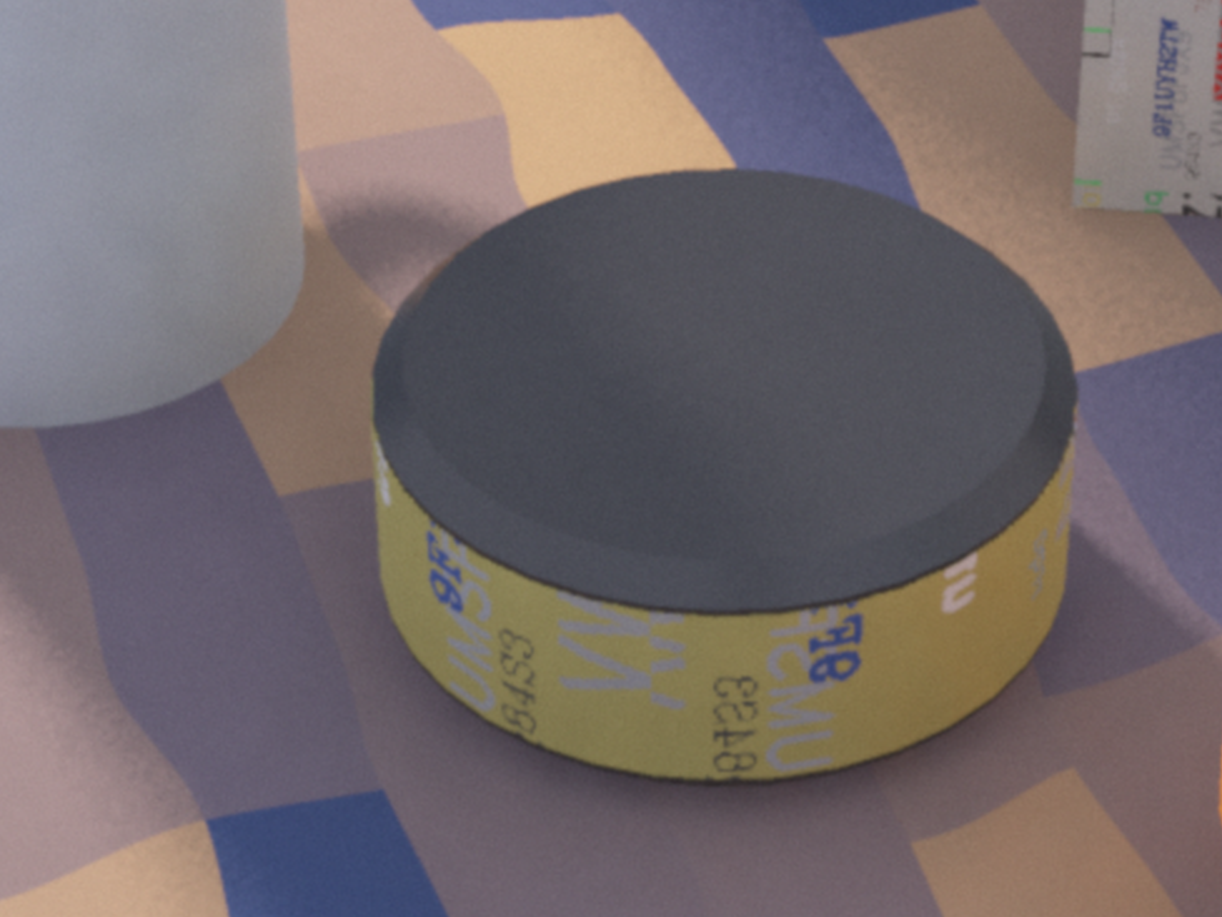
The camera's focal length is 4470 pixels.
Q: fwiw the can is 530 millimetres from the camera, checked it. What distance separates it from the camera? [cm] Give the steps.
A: Depth ≈ 53.0 cm (from the question)
No estimate is needed, so the answer is 53.0 cm.
